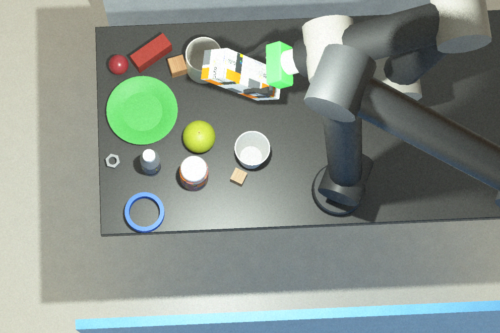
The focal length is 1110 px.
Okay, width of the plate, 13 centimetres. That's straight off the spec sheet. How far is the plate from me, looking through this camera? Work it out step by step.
True span = 13.0 cm (as stated)
Opposite edges: (117, 135), (166, 85)
Span in pixels = sqrt((166 - 117)^2 + (135 - 85)^2) = 70 px
Distance = focal length * true span / span in pixels = 1110 * 13.0 / 70 = 206.1 cm
